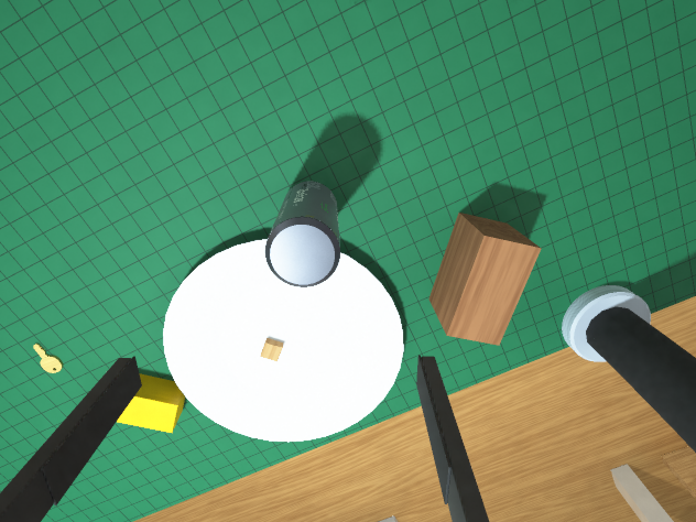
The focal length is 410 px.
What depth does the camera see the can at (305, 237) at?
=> 283 millimetres.
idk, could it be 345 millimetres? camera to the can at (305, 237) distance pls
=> 283 millimetres.
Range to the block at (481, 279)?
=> 366 millimetres.
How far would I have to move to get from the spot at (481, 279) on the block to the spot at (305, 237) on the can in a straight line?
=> 173 millimetres.
